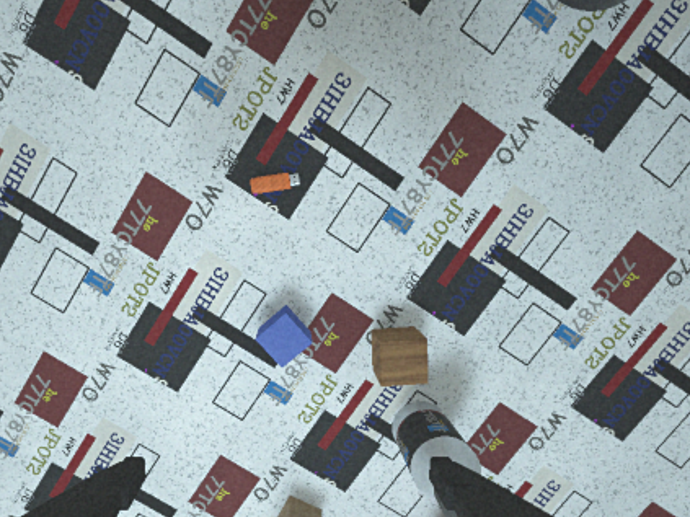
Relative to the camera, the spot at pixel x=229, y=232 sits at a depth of 0.31 m.
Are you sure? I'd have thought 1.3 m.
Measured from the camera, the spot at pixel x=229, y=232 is 0.31 m away.
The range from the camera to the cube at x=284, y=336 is 0.3 m.
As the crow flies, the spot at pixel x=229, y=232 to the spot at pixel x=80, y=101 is 0.14 m.
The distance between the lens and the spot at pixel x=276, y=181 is 0.31 m.
